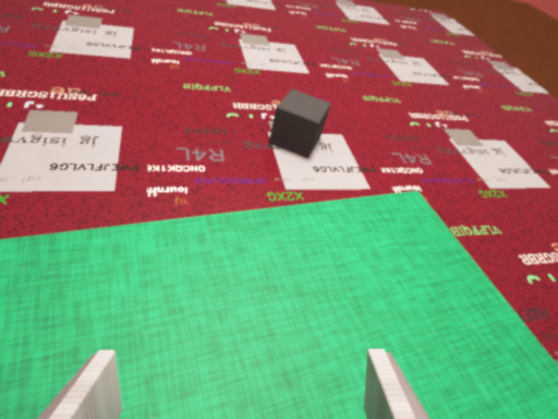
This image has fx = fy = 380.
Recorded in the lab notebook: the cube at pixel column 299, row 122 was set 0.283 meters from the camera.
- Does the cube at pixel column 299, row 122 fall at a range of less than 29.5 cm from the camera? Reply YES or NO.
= YES.
